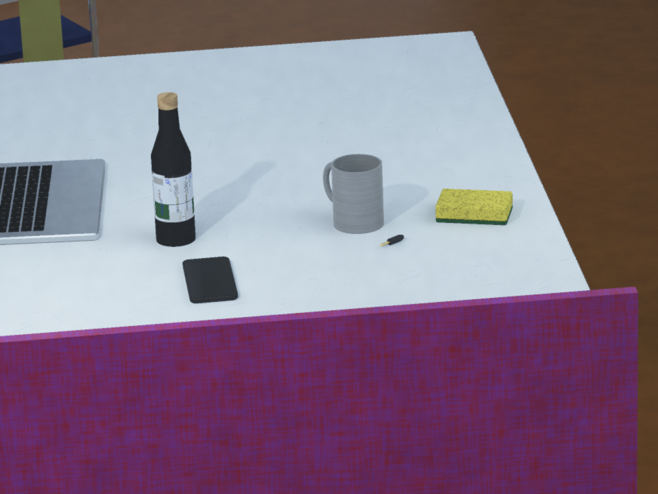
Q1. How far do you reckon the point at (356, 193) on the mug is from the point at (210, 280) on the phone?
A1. 0.28 m

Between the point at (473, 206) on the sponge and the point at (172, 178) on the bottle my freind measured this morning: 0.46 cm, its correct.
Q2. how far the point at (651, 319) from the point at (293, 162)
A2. 1.55 m

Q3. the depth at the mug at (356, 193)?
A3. 4.56 m

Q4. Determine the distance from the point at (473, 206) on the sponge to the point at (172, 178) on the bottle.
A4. It looks closer to 0.46 m, so I'd double-check that 0.46 cm.

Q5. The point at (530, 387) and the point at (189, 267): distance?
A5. 0.63 m

